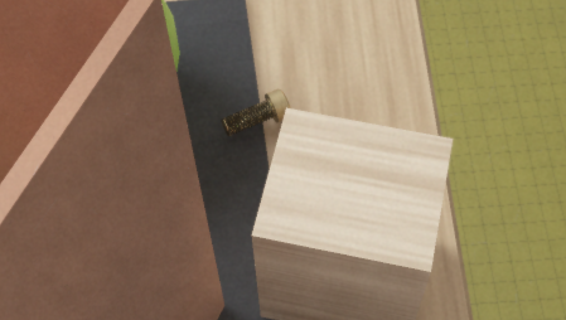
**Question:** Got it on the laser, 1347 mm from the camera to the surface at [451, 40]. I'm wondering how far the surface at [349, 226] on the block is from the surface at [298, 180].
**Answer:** It comes to 19 mm.

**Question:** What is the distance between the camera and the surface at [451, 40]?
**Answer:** No need to estimate: it's 1347 mm.

